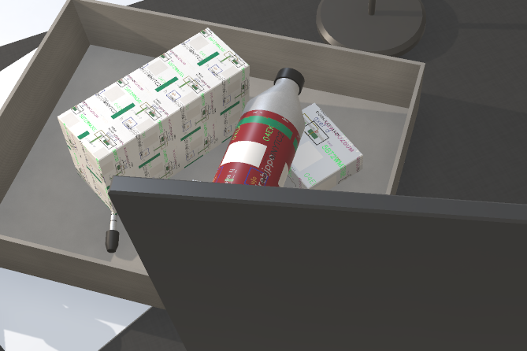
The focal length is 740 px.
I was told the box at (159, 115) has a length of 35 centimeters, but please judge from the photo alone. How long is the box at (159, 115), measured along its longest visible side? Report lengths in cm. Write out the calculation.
Distance from the camera ≈ 74.0 cm
Opposite edges: (77, 171), (242, 60)
Size in the image = √((242 − 77)² + (171 − 60)²) = 199 px
Physical size = distance from the camera × size in the image / focal length = 74.0 × 199 / 740 = 19.9 cm
